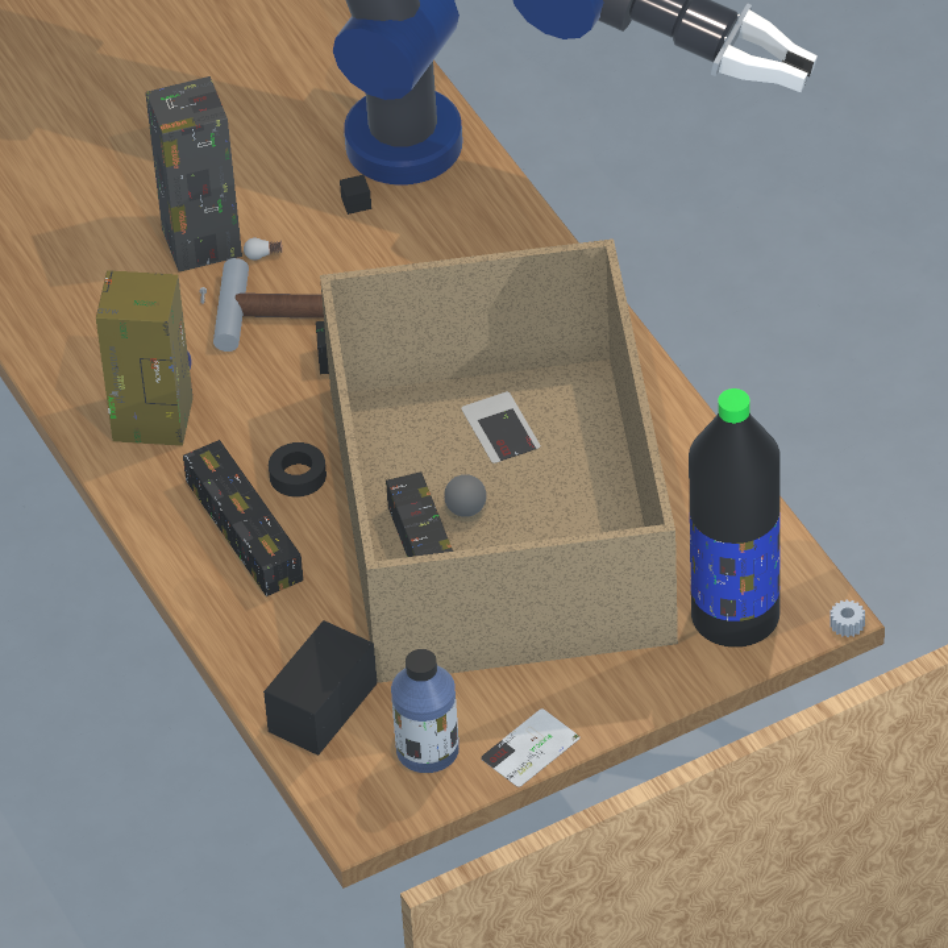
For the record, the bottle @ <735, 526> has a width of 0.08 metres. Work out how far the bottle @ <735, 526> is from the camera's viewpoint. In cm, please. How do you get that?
Actual size = 8.0 cm (from the question)
Edges: (690, 518), (780, 518)
Size in the image = 780 − 690 = 90 px
Focal length ≈ 5230 px
Distance from the camera = focal length × actual size / size in the image = 5230 × 8.0 / 90 = 464.9 cm
